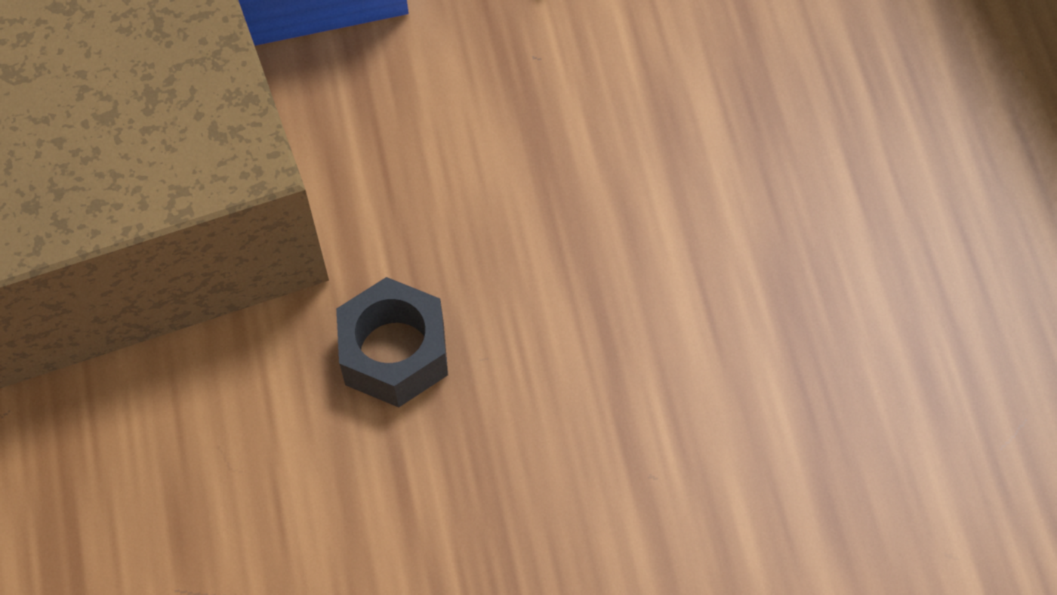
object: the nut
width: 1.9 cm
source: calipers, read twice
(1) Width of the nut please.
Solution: 1.9 cm
